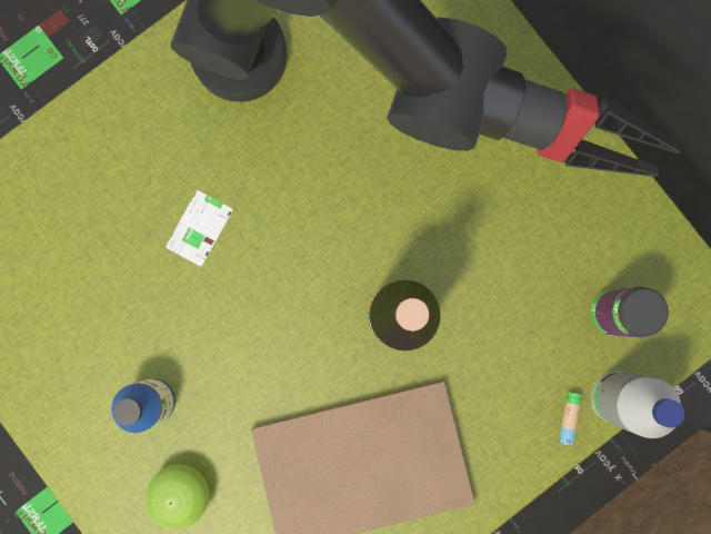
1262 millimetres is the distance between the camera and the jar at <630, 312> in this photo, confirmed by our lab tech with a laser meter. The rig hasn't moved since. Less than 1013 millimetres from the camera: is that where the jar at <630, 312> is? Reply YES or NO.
NO
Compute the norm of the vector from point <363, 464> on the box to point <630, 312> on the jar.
In the real scene, point <363, 464> on the box and point <630, 312> on the jar are separated by 510 millimetres, point to point.
